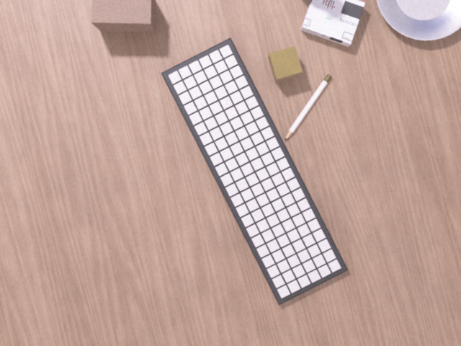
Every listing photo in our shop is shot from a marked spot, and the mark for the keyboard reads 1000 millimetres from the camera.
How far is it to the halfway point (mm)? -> 500 mm
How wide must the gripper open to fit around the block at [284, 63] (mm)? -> about 39 mm
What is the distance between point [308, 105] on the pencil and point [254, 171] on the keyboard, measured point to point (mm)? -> about 119 mm
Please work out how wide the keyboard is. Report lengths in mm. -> about 108 mm
